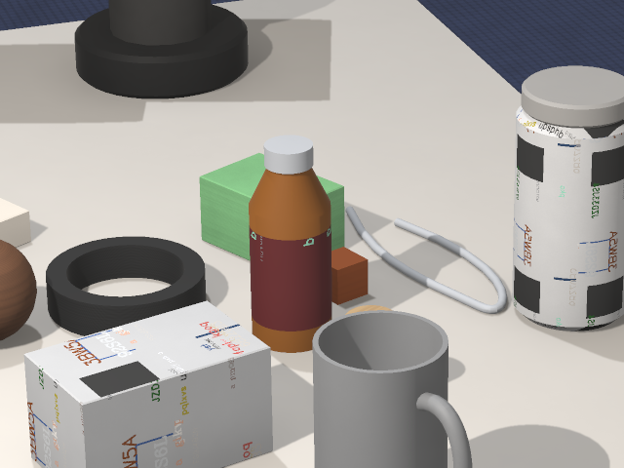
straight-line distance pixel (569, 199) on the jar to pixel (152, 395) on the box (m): 0.31
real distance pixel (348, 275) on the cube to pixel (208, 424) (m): 0.23
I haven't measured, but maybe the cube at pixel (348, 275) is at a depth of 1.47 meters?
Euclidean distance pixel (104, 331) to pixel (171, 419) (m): 0.07
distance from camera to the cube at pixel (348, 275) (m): 1.61
